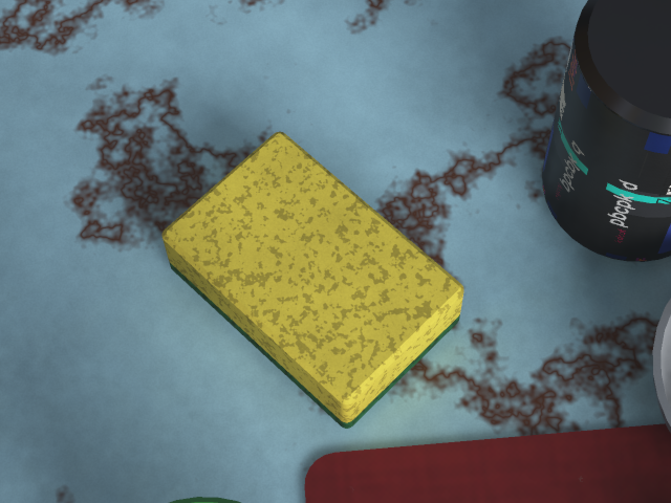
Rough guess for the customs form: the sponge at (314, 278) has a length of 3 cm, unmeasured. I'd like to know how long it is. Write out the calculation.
Distance from the camera ≈ 57.4 cm
Endpoints: (217, 184), (413, 366)
Span in the image = √((413 − 217)² + (366 − 184)²) = 267 px
Focal length ≈ 1450 px
True span = distance from the camera × span in the image ÷ focal length = 57.4 × 267 ÷ 1450 = 10.6 cm
